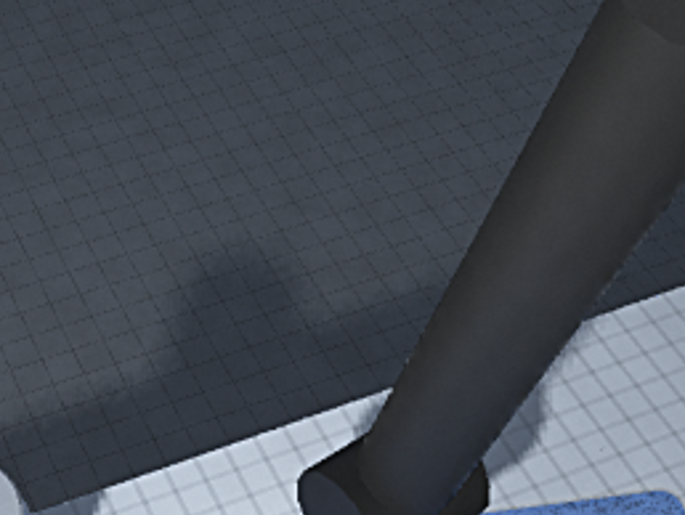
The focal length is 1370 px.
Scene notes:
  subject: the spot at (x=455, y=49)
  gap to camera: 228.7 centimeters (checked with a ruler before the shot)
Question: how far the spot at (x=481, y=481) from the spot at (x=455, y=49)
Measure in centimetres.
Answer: 164.7 centimeters

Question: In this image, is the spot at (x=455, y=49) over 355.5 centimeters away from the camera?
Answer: No

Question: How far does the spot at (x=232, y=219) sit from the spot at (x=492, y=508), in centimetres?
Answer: I get 118.2 centimeters.

